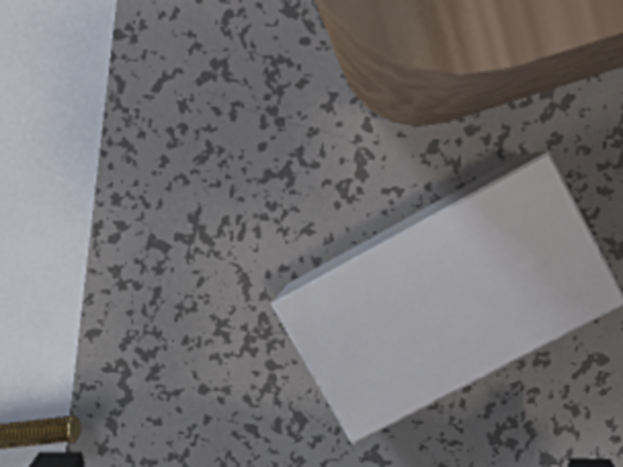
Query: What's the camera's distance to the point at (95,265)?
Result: Approximately 14.8 cm
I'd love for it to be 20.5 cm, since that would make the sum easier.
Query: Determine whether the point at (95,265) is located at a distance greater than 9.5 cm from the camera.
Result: Yes
